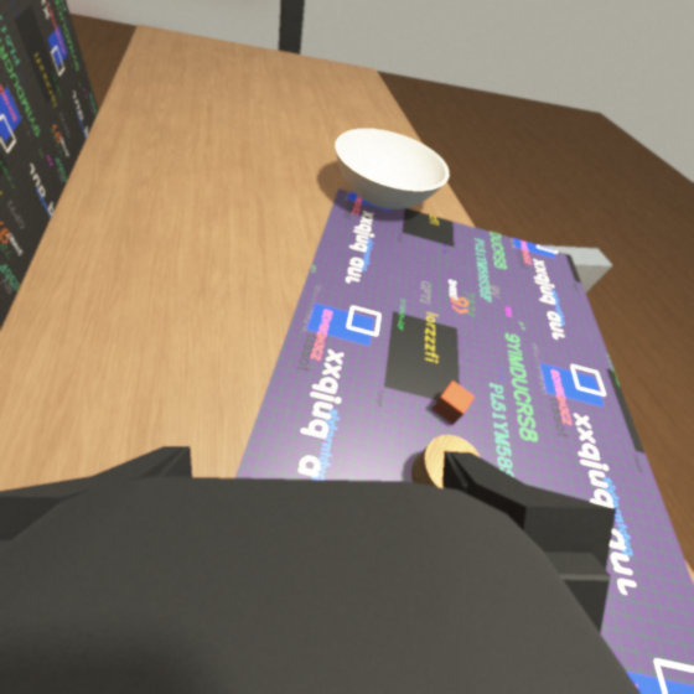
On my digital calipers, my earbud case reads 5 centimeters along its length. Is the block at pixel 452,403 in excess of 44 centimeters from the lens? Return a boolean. false
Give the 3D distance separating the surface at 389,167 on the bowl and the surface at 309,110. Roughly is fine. approx. 24 centimeters
